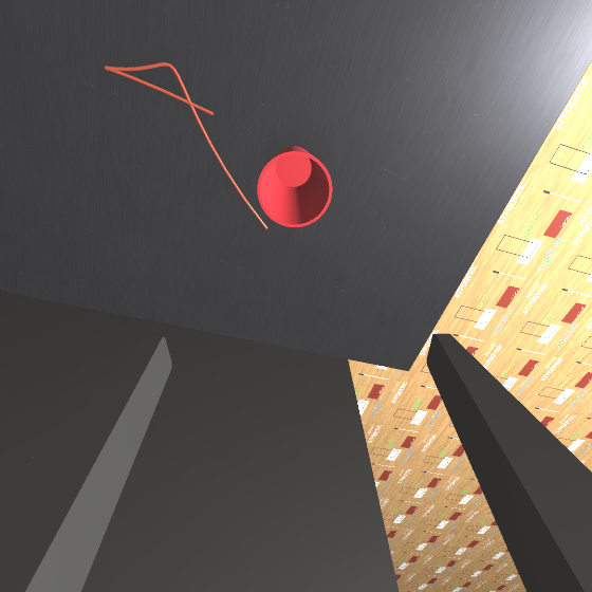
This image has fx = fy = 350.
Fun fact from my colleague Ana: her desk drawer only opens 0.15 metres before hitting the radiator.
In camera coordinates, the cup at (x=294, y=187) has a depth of 0.44 metres.
